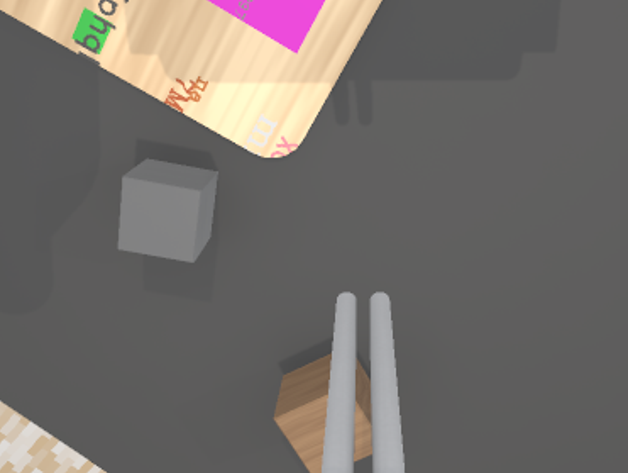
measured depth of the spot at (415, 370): 0.257 metres
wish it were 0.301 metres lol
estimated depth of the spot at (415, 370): 0.257 metres
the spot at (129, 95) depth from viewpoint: 0.229 metres
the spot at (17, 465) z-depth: 1.437 metres
